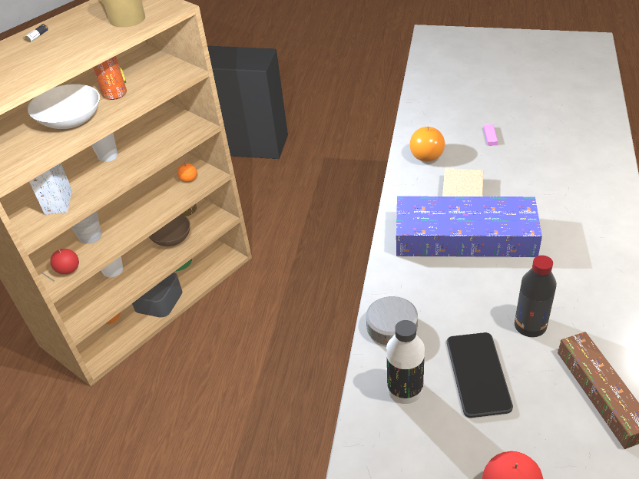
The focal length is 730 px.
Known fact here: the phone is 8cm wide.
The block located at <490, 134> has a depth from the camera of 164cm.
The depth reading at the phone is 119cm.
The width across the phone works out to 8cm.
